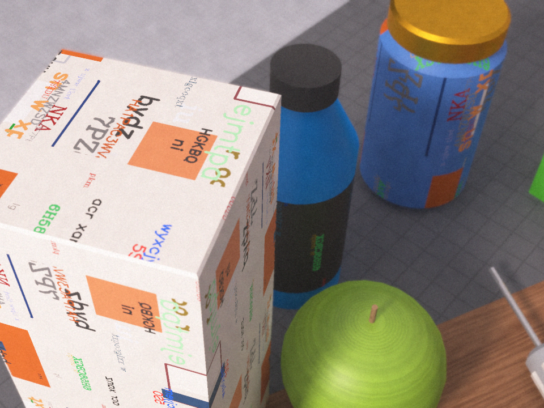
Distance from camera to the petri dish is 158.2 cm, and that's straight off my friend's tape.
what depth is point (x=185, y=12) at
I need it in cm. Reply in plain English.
The z-distance from the camera to point (x=185, y=12) is 174.2 cm.
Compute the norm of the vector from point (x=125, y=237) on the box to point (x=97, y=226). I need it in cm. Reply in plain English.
Point (x=125, y=237) on the box and point (x=97, y=226) are 0.8 cm apart.
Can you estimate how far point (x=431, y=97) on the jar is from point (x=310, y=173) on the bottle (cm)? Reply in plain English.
Straight-line distance, point (x=310, y=173) on the bottle to point (x=431, y=97) on the jar: 9.4 cm.
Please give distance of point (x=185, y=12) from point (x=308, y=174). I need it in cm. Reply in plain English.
The vector from point (x=185, y=12) to point (x=308, y=174) has a length of 149.7 cm.
